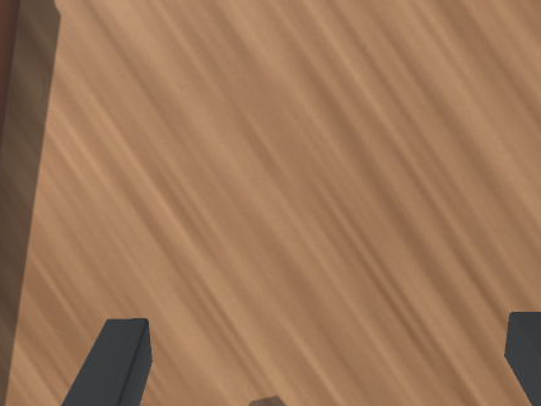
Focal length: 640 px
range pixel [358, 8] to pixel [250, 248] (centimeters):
6.1
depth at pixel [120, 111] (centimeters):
15.4
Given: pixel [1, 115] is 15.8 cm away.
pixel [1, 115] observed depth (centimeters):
15.8
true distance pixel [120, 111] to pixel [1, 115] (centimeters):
2.9
